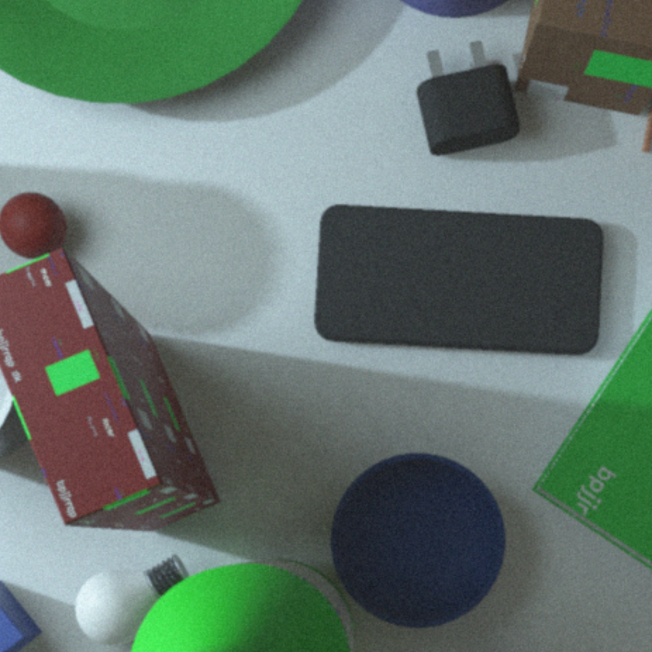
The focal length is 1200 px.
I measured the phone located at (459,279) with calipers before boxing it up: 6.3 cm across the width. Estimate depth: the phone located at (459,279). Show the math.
Physical size ≈ 6.3 cm (from the question)
Edge pixels: (455, 348), (463, 212)
Size in the image = √((463 − 455)² + (348 − 212)²) = 136 px
Distance = focal length × physical size ÷ size in the image = 1200 × 6.3 ÷ 136 = 55.6 cm
